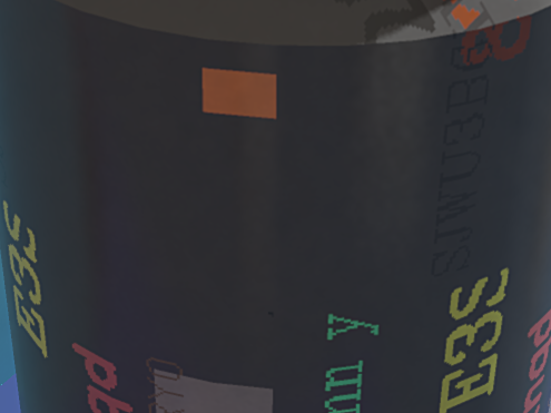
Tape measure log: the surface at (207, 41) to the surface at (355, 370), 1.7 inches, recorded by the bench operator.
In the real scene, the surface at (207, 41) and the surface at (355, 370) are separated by 1.7 inches, point to point.
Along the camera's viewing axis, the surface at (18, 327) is 7.1 inches out.
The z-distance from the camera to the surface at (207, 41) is 5.3 inches.
